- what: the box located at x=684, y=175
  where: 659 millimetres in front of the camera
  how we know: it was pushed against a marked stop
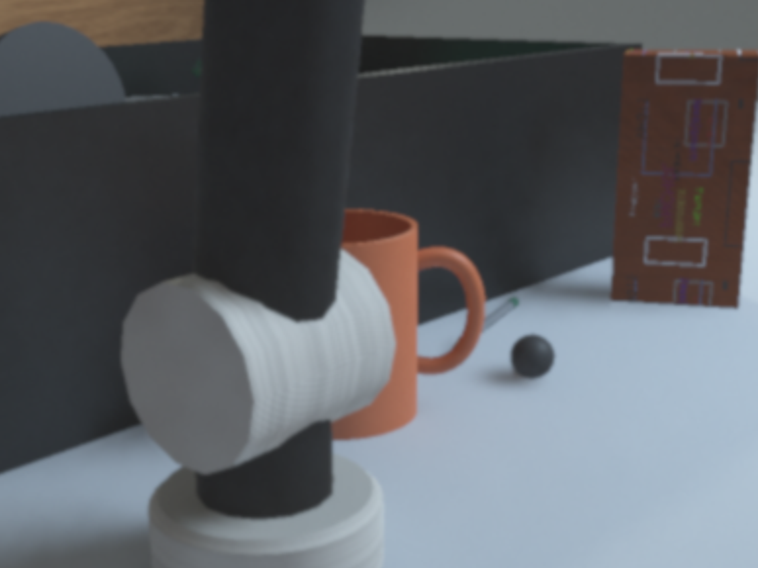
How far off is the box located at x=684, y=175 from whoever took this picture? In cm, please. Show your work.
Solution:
Distance from the camera ≈ 65.9 cm (from the question)
Answer: 65.9 cm
